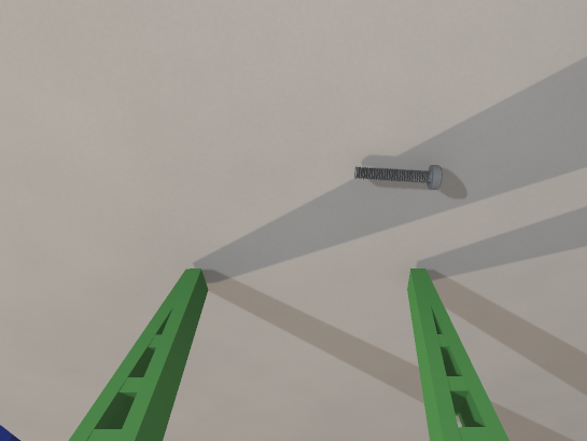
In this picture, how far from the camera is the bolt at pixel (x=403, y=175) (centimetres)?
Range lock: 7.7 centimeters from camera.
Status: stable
7.7 cm.

